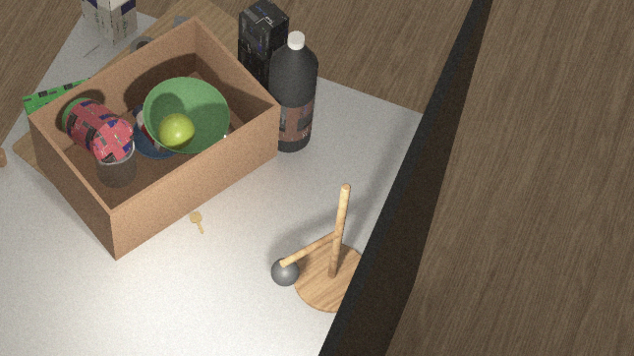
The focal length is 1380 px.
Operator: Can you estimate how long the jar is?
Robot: 0.14 m
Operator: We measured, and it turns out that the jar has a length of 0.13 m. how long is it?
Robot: 0.13 m
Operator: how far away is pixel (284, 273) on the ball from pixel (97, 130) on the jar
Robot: 0.39 m
